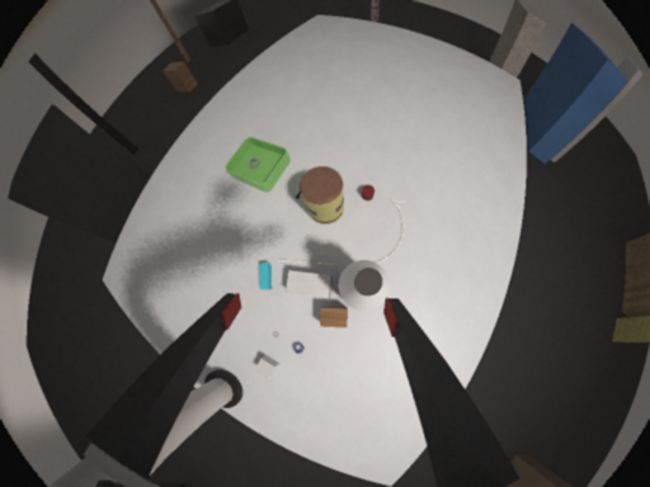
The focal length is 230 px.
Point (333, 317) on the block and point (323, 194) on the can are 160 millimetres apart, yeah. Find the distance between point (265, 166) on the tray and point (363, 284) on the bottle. 313 millimetres
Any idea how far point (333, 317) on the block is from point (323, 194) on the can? 160 millimetres
